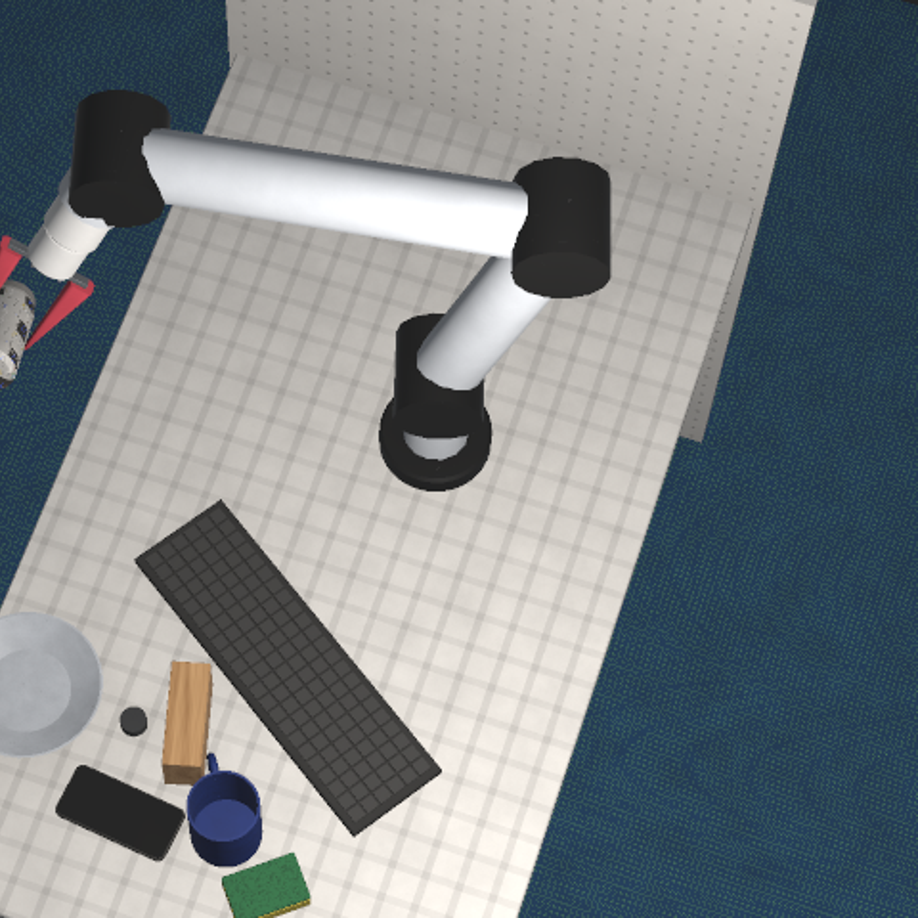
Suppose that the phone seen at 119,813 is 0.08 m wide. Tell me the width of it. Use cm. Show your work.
Physical size = 8.0 cm (given)
So the width is 8.0 cm.
